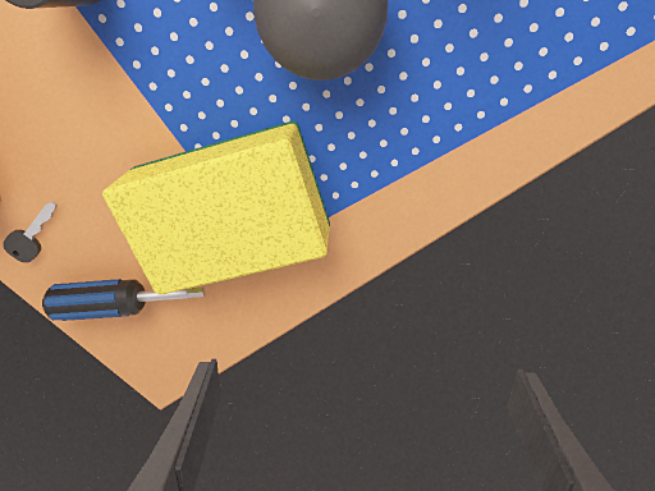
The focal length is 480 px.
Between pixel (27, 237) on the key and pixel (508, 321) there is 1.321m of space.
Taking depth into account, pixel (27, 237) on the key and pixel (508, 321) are 1.321m apart.
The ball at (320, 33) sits 0.184m from the camera.
